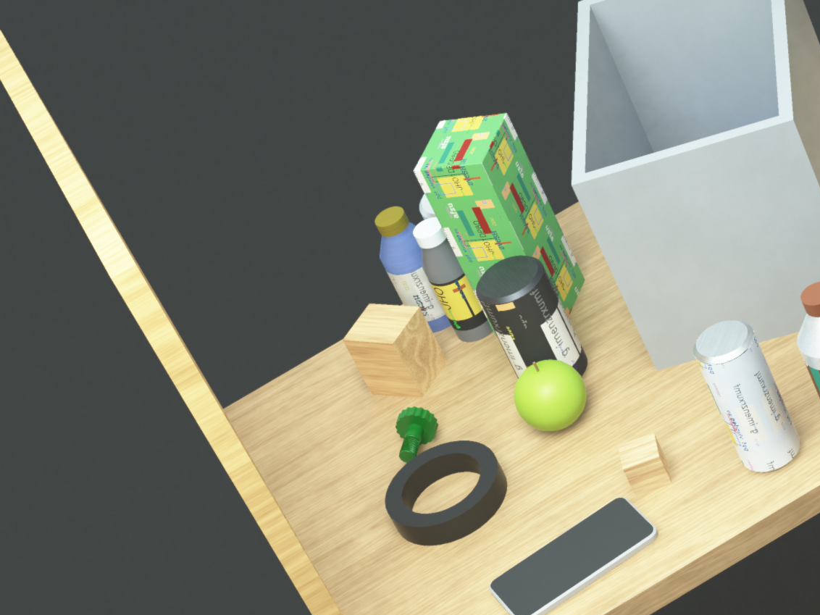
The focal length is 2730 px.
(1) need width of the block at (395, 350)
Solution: 0.08 m.
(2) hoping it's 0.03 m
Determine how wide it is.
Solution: 0.08 m.
